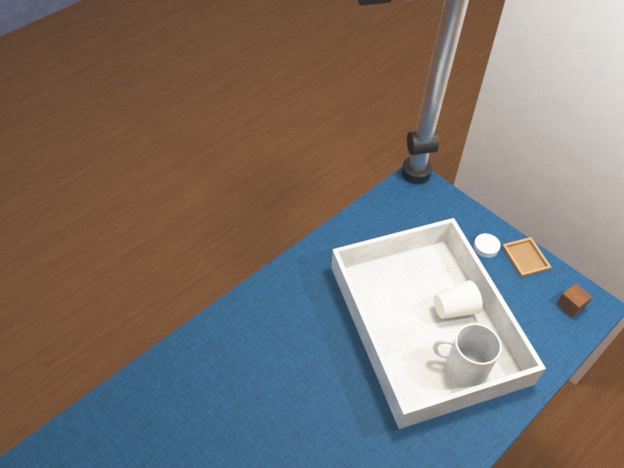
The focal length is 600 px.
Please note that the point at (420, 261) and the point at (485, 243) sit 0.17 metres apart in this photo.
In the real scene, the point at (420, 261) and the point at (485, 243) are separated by 0.17 metres, point to point.
